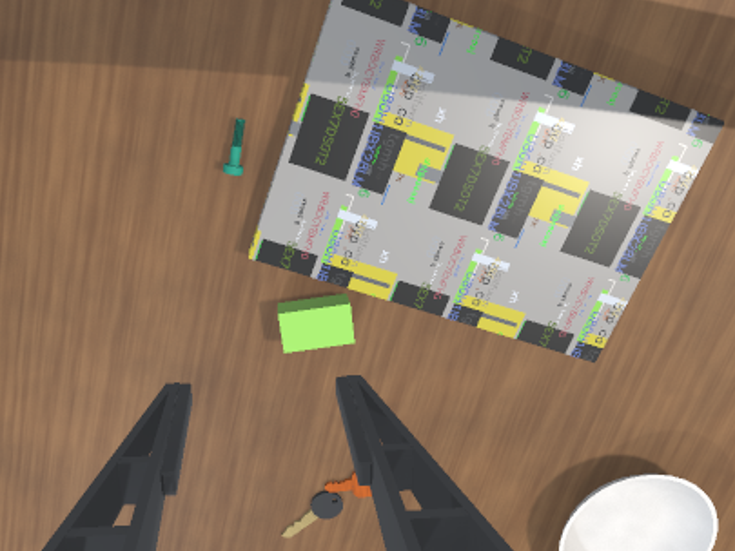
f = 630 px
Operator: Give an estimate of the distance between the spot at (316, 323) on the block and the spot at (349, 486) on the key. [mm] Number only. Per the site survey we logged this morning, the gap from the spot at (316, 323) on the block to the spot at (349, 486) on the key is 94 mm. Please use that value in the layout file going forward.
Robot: 94
